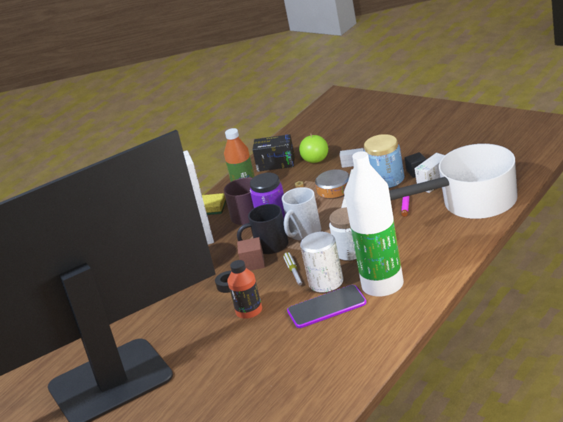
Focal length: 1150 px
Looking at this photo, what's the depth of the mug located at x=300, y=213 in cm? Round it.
256cm
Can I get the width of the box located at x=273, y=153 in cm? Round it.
10cm
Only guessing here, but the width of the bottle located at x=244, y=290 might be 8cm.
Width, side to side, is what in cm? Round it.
5cm
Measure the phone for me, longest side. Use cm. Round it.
15cm
